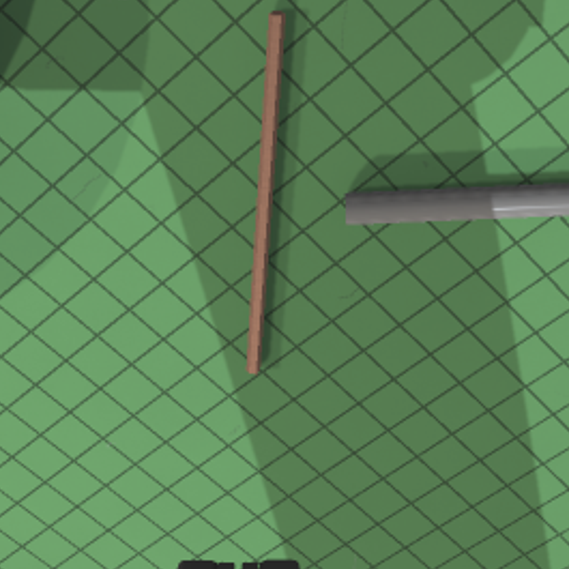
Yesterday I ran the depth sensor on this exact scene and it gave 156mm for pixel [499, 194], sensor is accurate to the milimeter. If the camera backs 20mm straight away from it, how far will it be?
176mm
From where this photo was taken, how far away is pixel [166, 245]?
About 167mm
